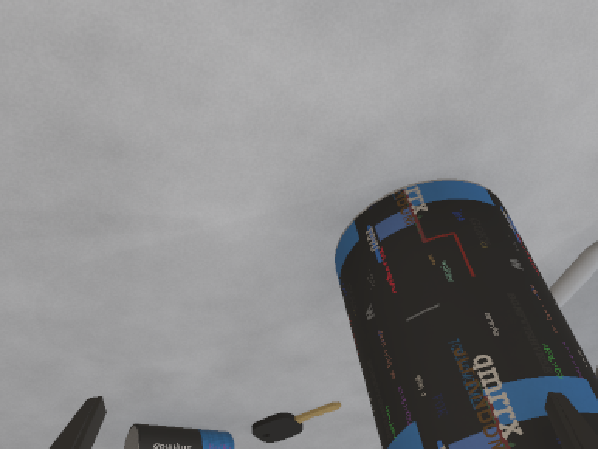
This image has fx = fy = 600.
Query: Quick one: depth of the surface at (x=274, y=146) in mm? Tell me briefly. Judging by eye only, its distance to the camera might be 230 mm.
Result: 185 mm, roughly.
